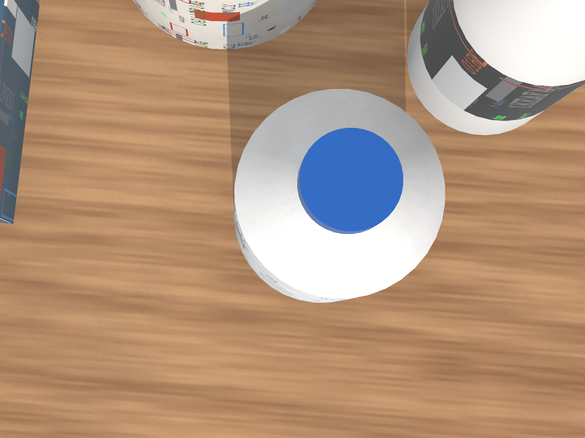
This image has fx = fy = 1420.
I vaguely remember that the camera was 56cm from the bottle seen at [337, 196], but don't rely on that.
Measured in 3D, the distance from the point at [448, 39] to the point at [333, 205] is 8.6cm.
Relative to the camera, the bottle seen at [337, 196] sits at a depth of 40.7cm.
